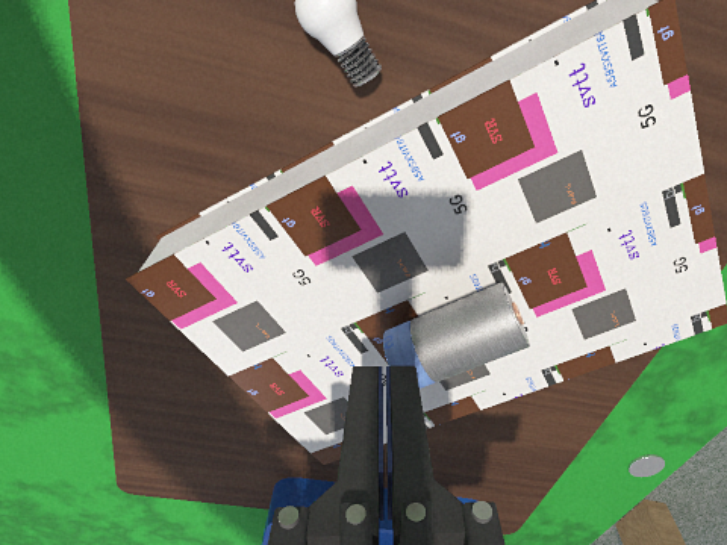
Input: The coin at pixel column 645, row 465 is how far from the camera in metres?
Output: 0.311 meters
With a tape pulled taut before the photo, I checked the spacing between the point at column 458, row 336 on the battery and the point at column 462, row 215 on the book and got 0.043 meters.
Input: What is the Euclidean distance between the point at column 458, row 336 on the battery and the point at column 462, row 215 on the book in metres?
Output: 0.043 meters
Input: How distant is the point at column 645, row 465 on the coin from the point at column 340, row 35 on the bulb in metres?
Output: 0.316 meters
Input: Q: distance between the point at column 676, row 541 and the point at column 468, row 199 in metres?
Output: 2.351 meters
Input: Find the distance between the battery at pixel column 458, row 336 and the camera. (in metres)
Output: 0.175 meters
